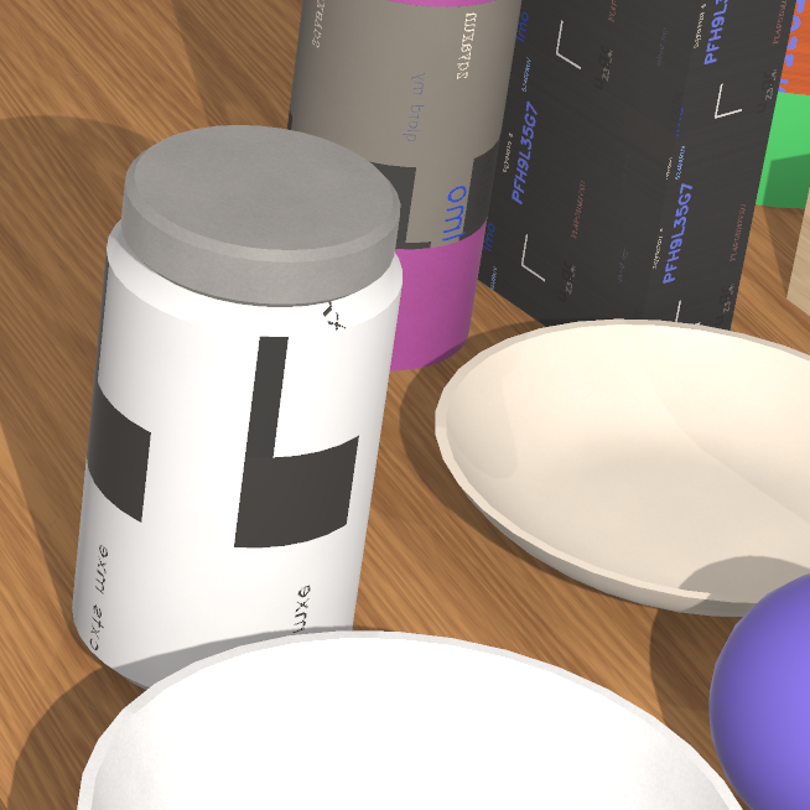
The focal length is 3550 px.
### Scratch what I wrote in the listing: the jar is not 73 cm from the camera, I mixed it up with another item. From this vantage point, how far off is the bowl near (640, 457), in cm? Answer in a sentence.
The distance between the lens and the bowl near (640, 457) is 97.7 cm.

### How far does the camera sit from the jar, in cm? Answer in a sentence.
Along the camera's viewing axis, the jar is 81.5 cm out.

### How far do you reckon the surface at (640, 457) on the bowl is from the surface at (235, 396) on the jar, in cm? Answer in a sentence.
Going straight from the surface at (640, 457) on the bowl to the surface at (235, 396) on the jar covers 19.9 cm.

